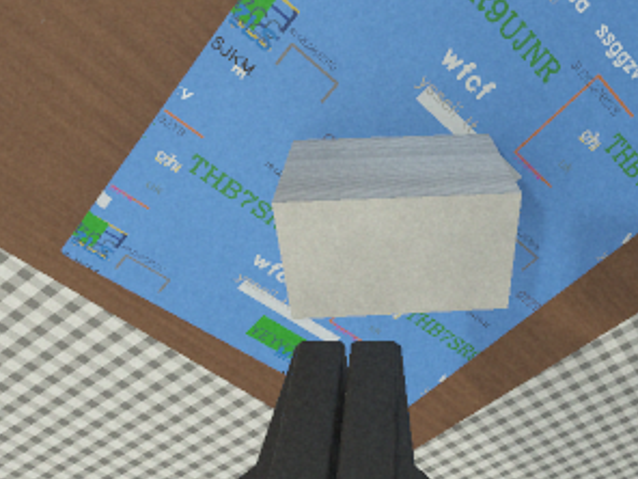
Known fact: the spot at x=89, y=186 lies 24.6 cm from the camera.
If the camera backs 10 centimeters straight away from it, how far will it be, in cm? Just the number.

34.6

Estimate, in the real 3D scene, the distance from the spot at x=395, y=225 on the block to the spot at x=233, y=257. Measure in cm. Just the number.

10.2

